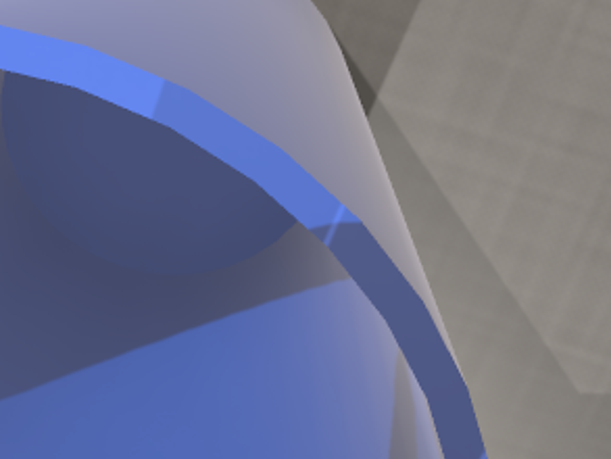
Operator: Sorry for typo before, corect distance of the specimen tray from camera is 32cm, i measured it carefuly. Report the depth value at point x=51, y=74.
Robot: 8cm
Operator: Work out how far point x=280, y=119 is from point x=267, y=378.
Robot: 8cm
